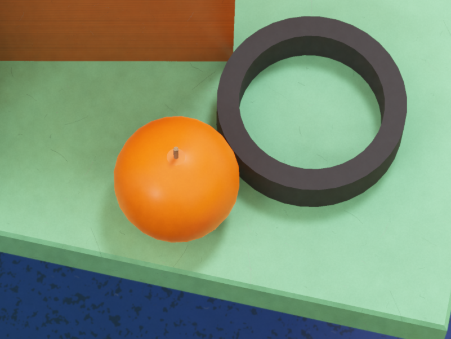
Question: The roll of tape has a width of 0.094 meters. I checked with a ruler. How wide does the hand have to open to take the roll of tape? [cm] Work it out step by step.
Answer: Actual span ≈ 9.4 cm (from the question)
So the width is 9.4 cm.
